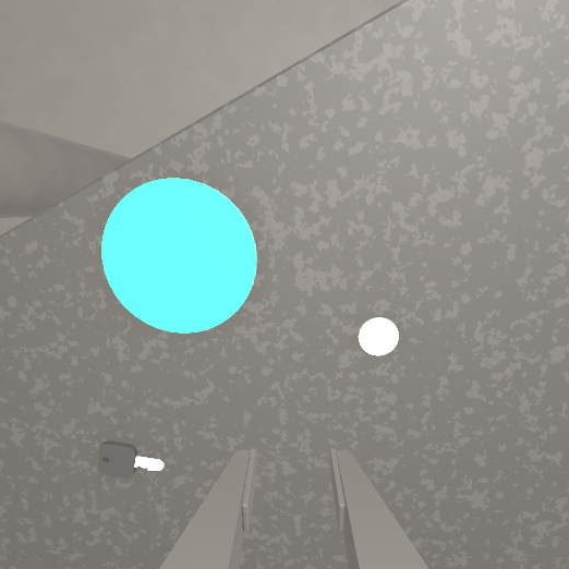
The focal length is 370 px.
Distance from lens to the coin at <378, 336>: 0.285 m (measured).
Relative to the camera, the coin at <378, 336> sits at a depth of 0.285 m.
